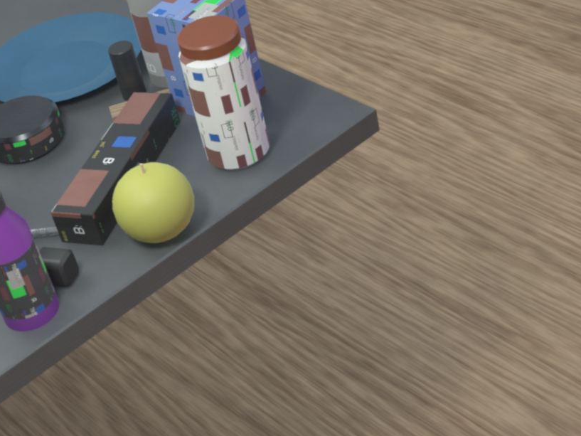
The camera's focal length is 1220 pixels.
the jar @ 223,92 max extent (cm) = 15.1
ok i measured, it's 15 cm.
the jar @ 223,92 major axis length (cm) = 15
